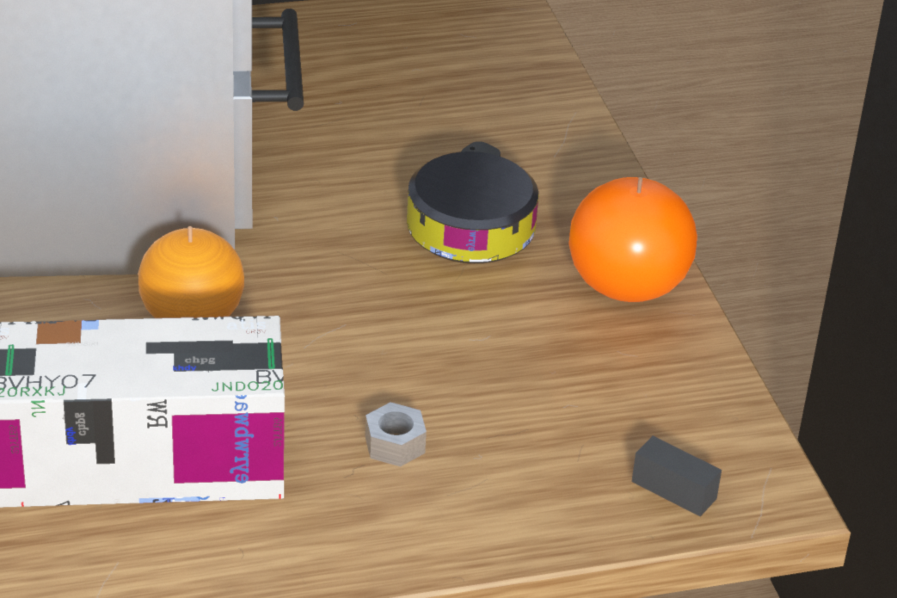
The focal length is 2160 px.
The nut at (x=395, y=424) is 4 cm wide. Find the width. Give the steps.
Actual size ≈ 4.0 cm (your figure)
No estimate is needed, so the answer is 4.0 cm.
